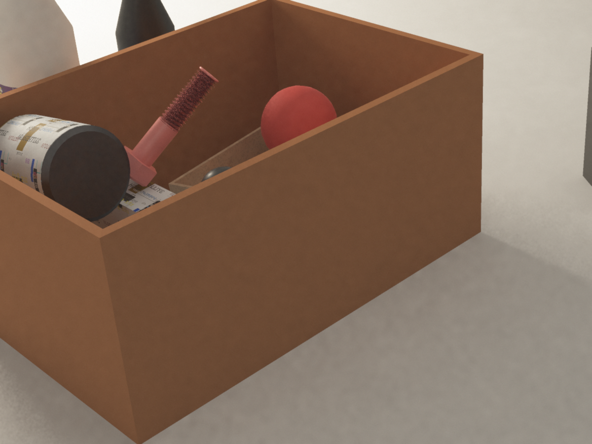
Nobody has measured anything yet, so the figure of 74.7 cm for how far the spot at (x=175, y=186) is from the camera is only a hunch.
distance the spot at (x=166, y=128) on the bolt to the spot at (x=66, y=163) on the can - 9.9 cm
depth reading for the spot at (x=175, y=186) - 92.9 cm
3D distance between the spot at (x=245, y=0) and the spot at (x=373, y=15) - 20.6 cm
